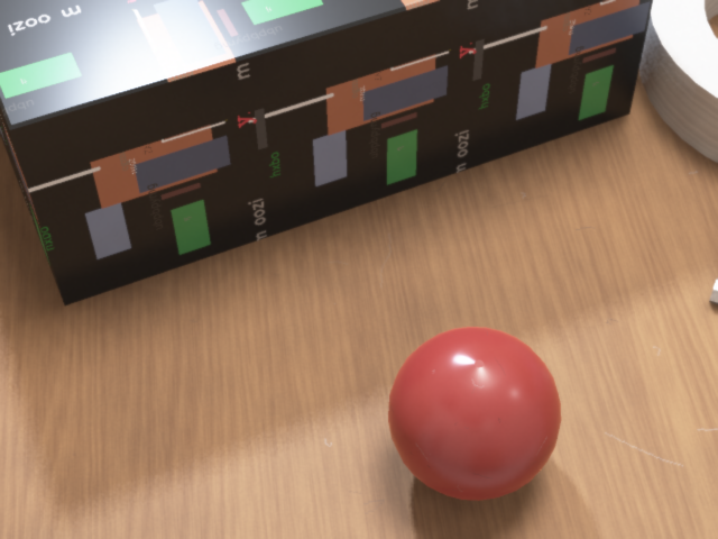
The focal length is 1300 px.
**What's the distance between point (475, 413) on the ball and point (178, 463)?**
approximately 0.085 meters

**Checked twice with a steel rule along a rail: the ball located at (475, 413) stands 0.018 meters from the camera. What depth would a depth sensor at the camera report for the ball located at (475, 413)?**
I think there's been a mix-up: it looks like 0.302 meters, not 0.018 meters.

